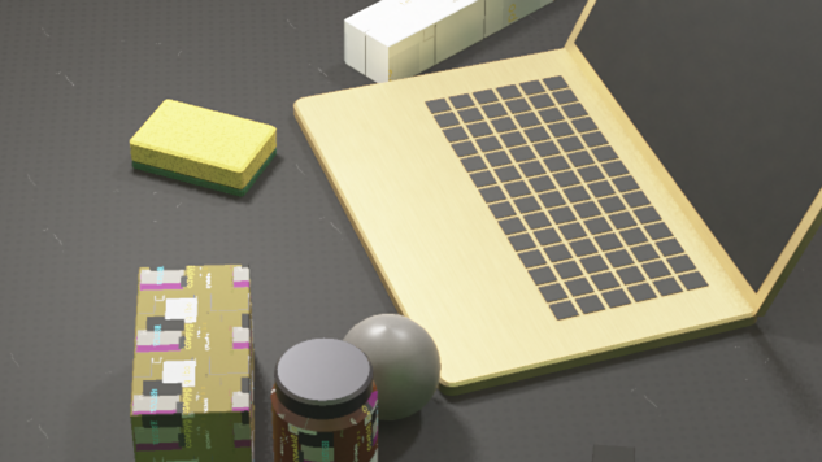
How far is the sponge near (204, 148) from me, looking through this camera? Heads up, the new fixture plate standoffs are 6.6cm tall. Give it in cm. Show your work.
True span ≈ 9.5 cm
Opposite edges: (139, 131), (267, 164)
Span in pixels = √((267 - 139)² + (164 - 131)²) = 132 px
Focal length ≈ 2110 px
Distance from the camera = focal length · true span / span in pixels = 2110 · 9.5 / 132 = 151.9 cm
